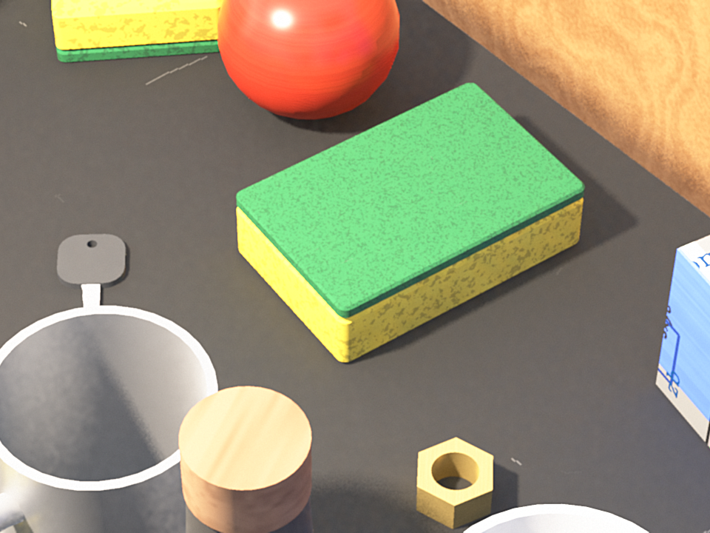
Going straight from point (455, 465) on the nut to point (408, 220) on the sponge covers 10 cm.
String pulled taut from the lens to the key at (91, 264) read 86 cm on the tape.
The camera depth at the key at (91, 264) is 86 cm.
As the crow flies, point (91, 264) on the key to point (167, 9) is 12.6 cm.
